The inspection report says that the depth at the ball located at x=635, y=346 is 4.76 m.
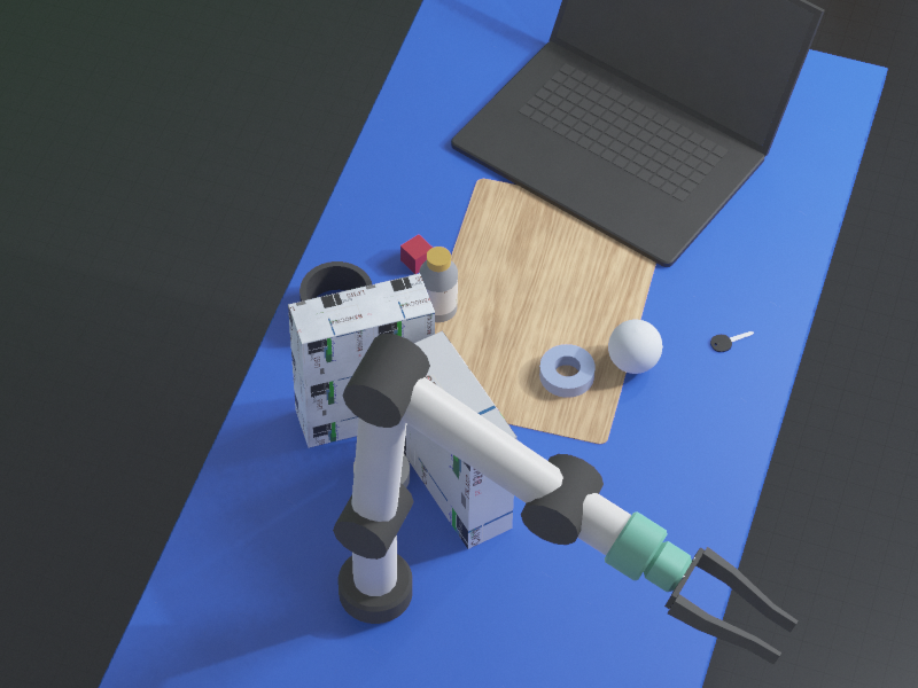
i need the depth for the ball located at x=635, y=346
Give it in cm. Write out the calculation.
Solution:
Distance from the camera ~ 476.0 cm (given)
Answer: 476.0 cm
